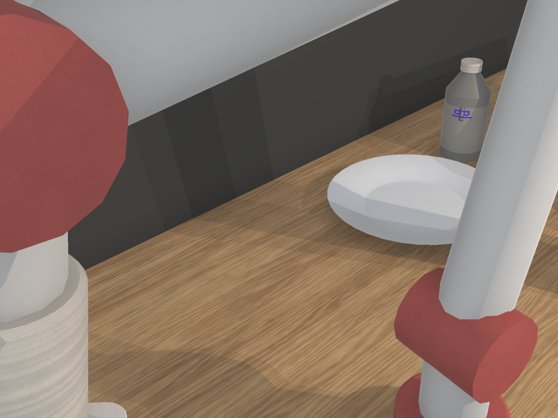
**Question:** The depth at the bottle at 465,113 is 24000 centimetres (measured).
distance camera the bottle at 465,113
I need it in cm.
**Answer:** About 95.3 centimetres, going by the photo. Is 24000 centimetres a typo?

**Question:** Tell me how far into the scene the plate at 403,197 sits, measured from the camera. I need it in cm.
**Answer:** 90.2 centimetres

